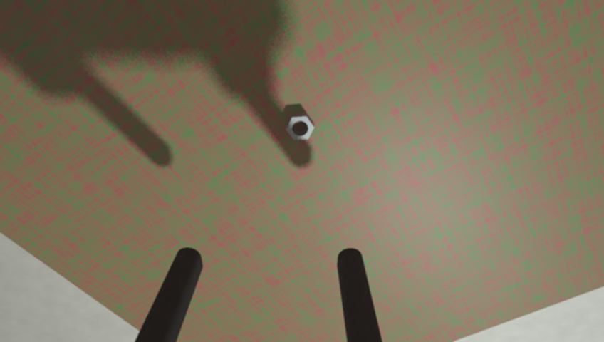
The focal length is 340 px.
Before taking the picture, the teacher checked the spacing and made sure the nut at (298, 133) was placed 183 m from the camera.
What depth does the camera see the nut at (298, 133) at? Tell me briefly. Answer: Roughly 183 mm. The 183 m figure must have the wrong number or unit.
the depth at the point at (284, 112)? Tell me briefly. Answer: Around 182 mm.
